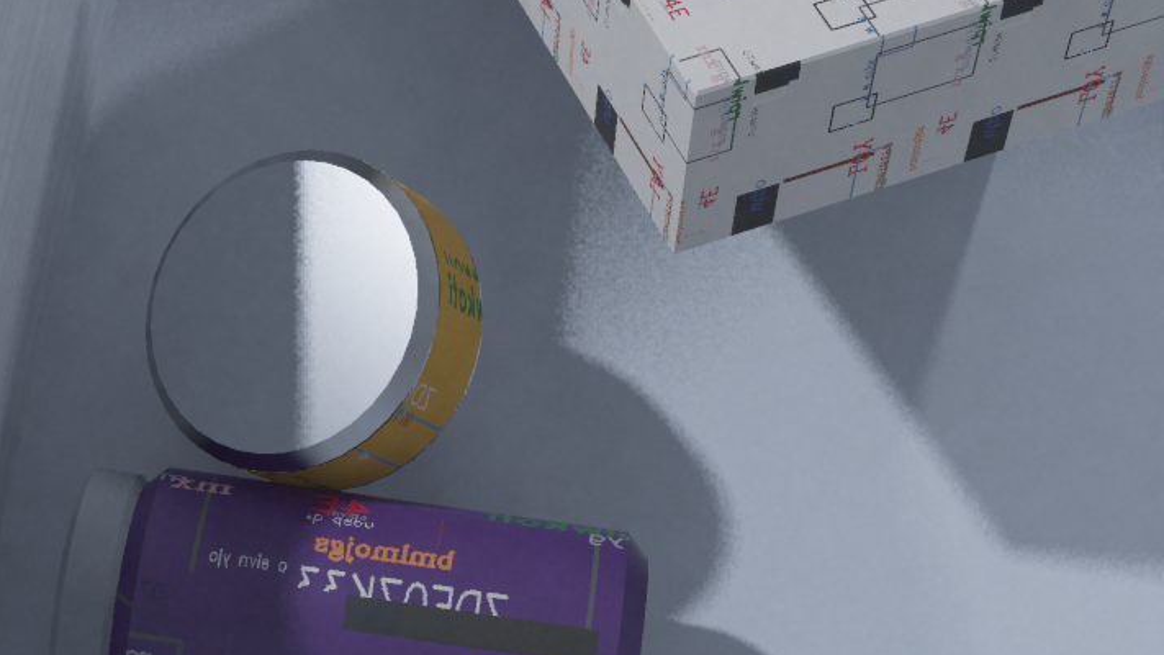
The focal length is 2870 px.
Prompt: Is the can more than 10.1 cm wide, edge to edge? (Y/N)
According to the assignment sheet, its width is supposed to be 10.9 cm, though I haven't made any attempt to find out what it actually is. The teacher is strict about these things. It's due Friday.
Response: N

